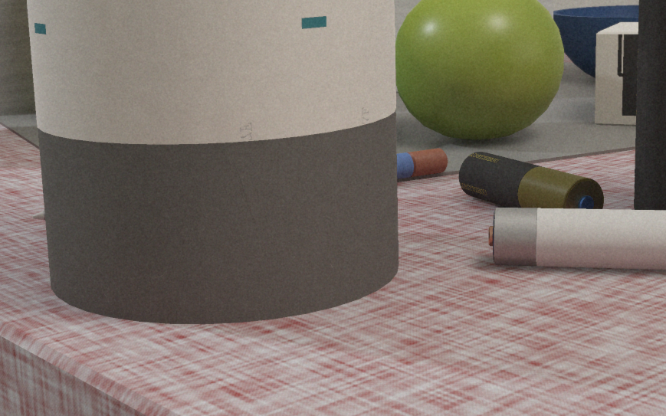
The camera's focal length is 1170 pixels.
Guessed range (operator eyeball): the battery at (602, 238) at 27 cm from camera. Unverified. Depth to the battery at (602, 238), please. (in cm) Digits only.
28.2
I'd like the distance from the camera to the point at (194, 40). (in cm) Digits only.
24.1
